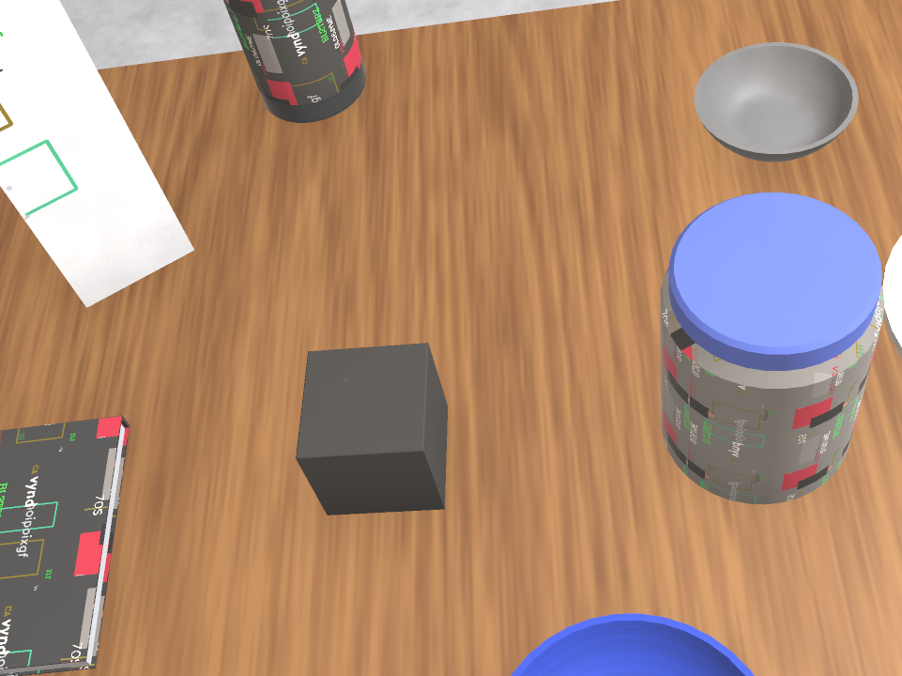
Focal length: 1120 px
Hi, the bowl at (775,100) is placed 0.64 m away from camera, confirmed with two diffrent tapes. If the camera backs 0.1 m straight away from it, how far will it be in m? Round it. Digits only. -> 0.74
